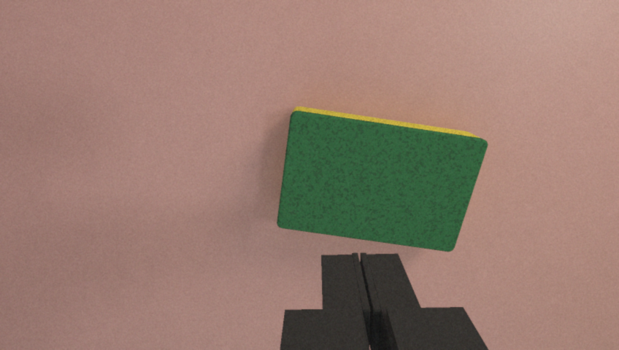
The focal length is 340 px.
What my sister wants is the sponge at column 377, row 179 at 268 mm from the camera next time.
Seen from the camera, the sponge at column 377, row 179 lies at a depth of 199 mm.
